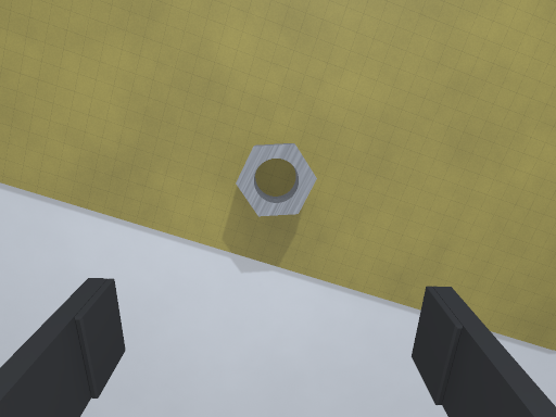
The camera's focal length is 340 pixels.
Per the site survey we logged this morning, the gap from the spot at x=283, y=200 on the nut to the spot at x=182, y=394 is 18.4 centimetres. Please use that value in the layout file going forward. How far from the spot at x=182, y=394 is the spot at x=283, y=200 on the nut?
I get 18.4 centimetres.

